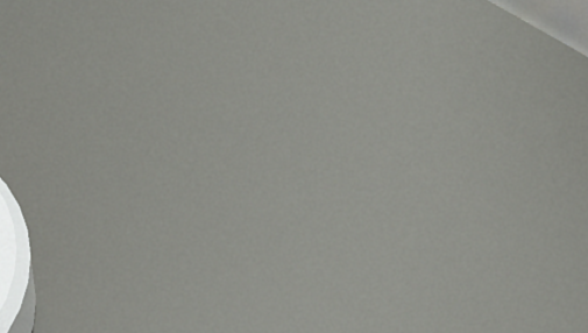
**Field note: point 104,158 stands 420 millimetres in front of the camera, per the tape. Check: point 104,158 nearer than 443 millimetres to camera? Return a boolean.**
true

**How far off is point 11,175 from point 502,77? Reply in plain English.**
It comes to 171 millimetres.

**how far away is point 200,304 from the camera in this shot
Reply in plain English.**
That's 392 millimetres.

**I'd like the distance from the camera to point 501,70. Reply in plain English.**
The depth is 459 millimetres.

